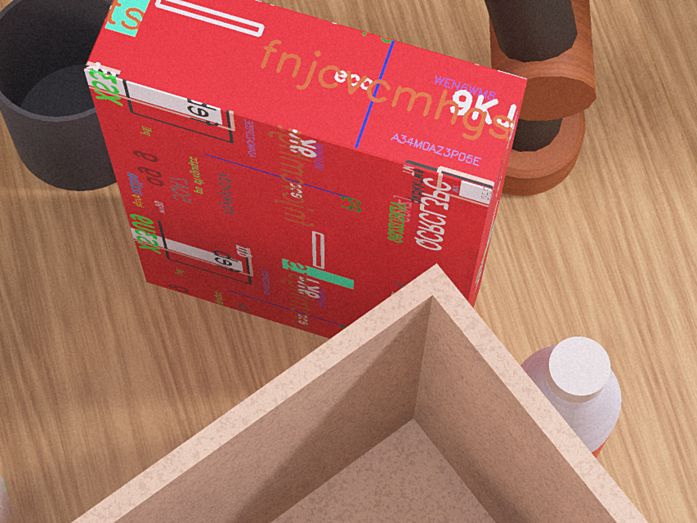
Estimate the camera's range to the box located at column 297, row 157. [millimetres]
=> 815 millimeters.
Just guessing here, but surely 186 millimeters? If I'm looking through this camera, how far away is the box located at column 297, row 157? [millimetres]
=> 815 millimeters.
